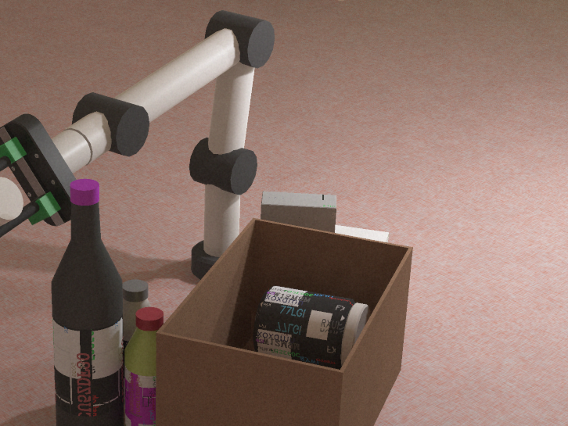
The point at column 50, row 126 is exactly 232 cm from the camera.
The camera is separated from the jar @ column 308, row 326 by 153 cm.
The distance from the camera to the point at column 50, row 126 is 232 cm.
